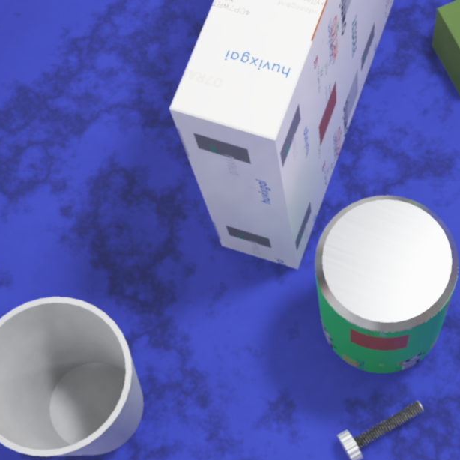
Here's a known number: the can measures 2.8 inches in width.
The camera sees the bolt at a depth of 23.7 inches.
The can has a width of 2.8 inches.
